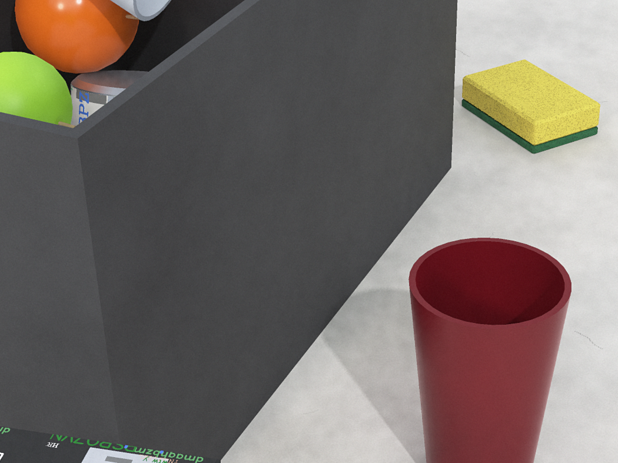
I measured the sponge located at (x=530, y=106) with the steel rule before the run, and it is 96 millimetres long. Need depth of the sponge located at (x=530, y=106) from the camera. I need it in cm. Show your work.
Real size = 9.6 cm (as stated)
Opposite edges: (473, 73), (583, 138)
Apparent size = sqrt((583 - 473)^2 + (138 - 73)^2) = 128 px
Focal length: about 1290 px
Distance = focal length * real size / apparent size = 1290 * 9.6 / 128 = 96.8 cm
